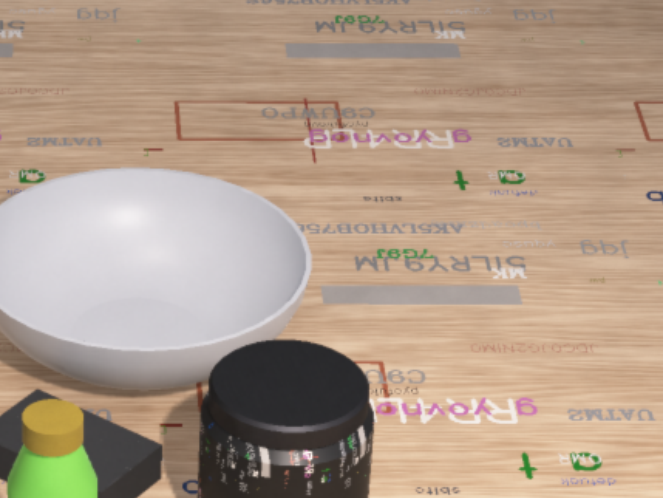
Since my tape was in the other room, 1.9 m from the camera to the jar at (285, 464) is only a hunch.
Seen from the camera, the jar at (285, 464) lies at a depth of 1.5 m.
